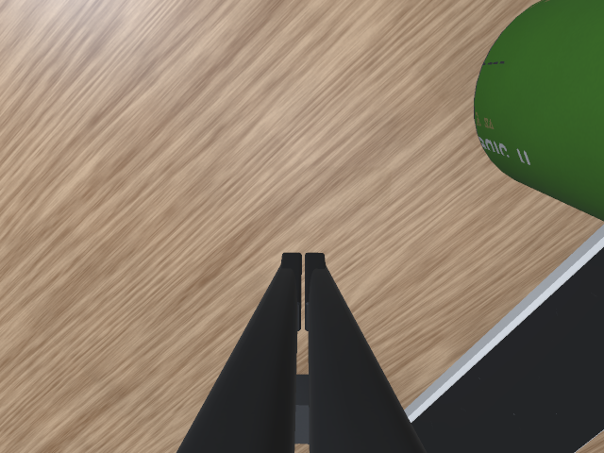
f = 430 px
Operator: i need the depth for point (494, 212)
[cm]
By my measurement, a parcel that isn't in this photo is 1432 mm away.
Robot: 16.6
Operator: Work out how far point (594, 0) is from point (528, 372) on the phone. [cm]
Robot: 14.1
